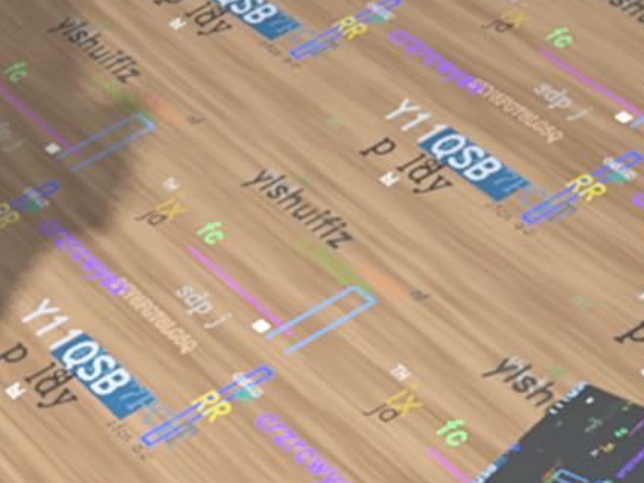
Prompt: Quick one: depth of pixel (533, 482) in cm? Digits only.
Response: 117.2

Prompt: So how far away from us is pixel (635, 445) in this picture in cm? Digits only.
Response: 117.5

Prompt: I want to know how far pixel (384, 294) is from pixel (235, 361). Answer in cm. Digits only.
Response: 7.4

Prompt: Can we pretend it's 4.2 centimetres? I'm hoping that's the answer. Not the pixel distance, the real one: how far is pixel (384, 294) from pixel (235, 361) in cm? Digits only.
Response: 7.4

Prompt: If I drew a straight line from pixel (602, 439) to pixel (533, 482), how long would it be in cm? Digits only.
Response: 3.4

